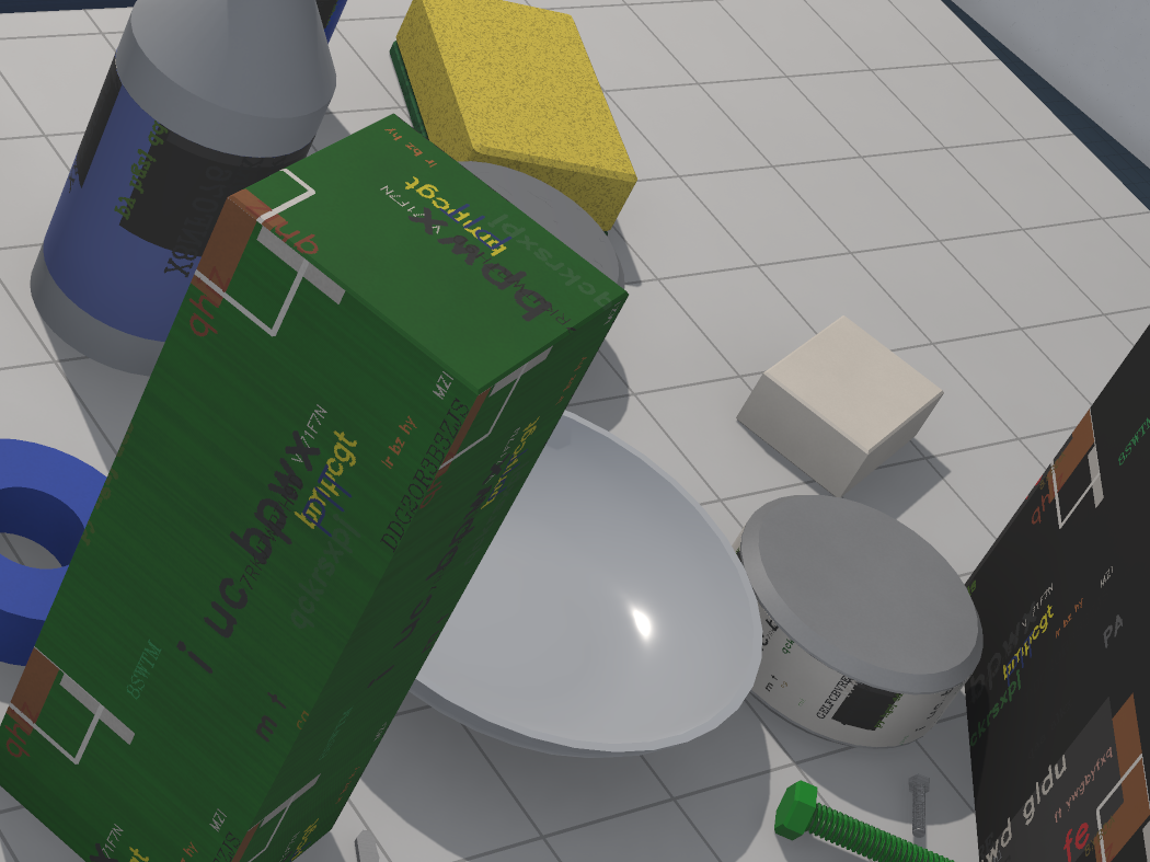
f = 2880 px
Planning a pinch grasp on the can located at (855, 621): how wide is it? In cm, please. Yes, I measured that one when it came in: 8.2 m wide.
Roughly 8.2 cm. The 8.2 m figure must have the wrong number or unit.
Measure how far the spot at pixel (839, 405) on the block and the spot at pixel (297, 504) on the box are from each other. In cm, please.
37.9 cm
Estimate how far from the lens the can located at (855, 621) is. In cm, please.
89.3 cm
